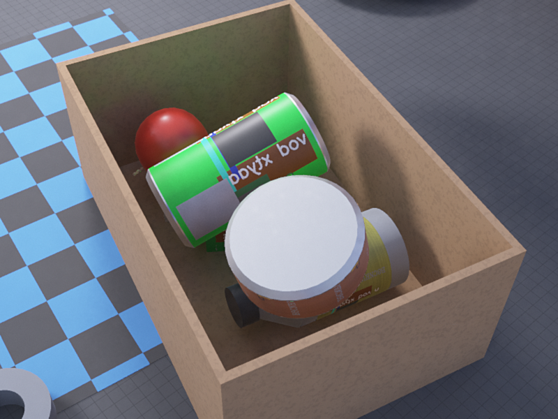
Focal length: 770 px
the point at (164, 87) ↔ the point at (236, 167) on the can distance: 13.7 cm
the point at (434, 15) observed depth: 83.8 cm
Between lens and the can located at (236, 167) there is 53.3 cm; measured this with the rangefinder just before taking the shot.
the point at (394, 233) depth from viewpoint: 54.6 cm
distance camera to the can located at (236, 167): 53.3 cm
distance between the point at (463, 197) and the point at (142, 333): 24.6 cm
